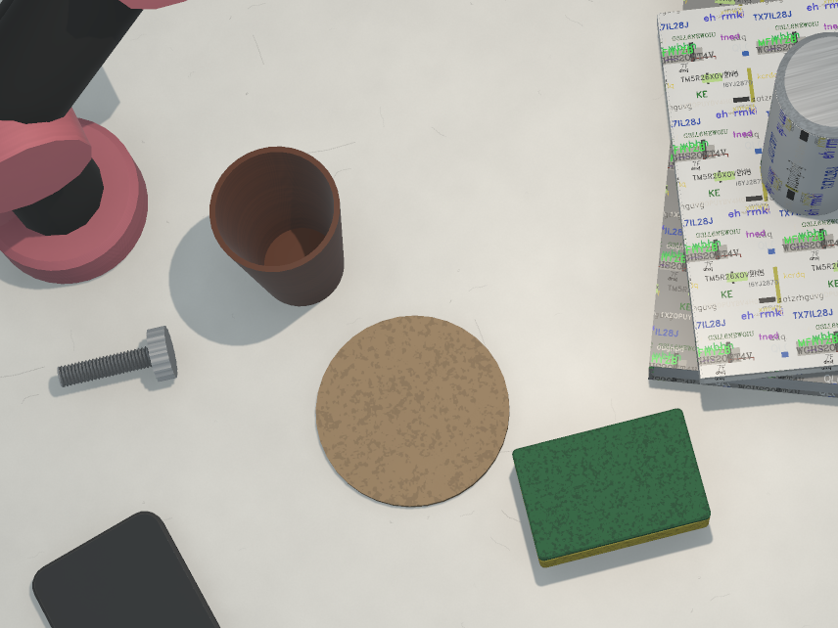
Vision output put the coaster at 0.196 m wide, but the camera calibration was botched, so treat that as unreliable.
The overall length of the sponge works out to 0.091 m.
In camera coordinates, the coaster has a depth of 1.242 m.
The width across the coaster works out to 0.103 m.
